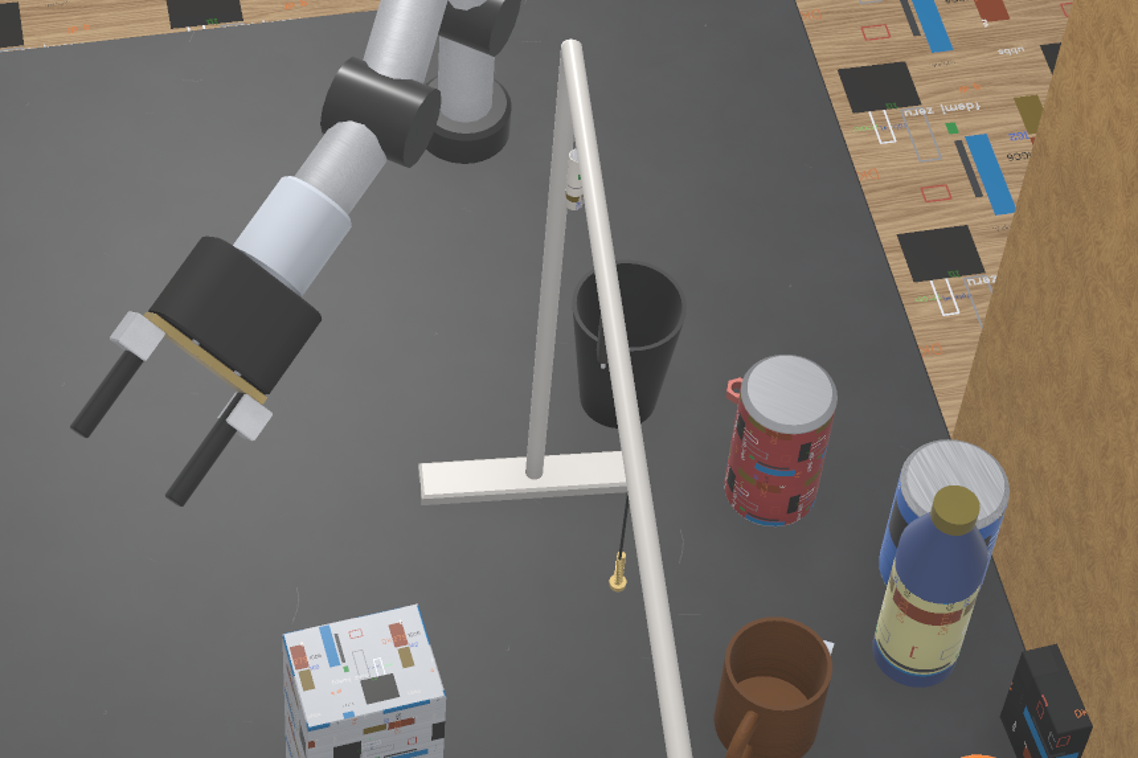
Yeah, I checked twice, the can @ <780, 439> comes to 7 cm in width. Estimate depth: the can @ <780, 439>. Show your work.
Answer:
Actual size ≈ 7.0 cm, as given
Opposite edges: (733, 431), (827, 450)
Apparent size = √((827 − 733)² + (450 − 431)²) = 96 px
Focal length ≈ 2920 px
Depth = focal length × actual size ÷ apparent size = 2920 × 7.0 ÷ 96 = 212.9 cm
